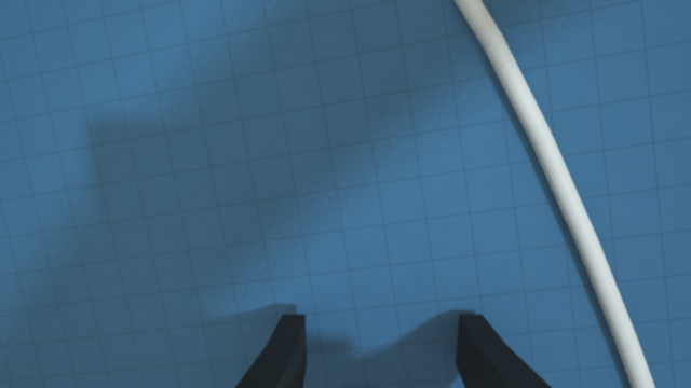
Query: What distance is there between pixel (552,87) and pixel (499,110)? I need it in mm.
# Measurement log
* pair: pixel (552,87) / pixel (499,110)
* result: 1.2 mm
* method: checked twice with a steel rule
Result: Roughly 16 mm. The 1.2 mm figure must have the wrong number or unit.
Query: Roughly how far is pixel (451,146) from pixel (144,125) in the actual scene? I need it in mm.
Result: 102 mm
